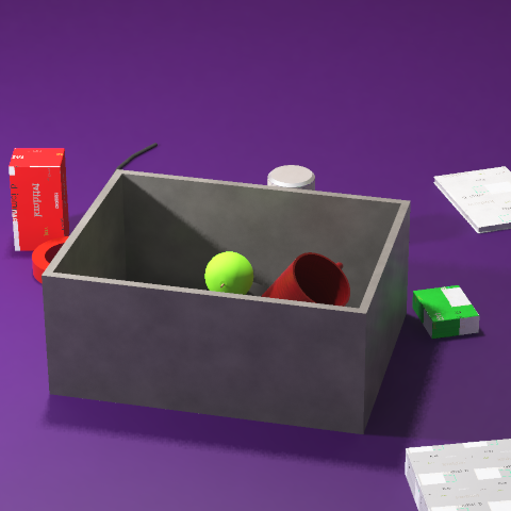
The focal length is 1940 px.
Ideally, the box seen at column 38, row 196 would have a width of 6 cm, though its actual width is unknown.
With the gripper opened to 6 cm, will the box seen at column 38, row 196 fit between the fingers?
No.

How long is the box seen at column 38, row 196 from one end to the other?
close to 13 cm

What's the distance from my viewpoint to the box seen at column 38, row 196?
The camera is 271 cm from the box seen at column 38, row 196.

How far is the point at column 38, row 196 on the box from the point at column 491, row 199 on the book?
67 cm or so.

